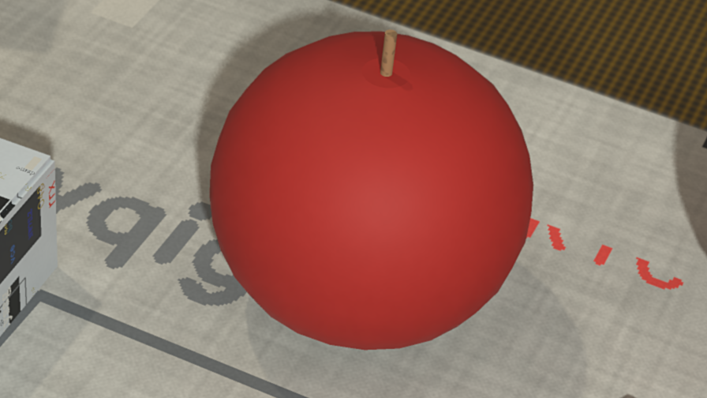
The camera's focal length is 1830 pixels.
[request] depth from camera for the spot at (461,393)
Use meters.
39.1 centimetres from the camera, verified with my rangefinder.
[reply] 0.391 m
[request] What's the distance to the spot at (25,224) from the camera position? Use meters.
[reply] 0.385 m
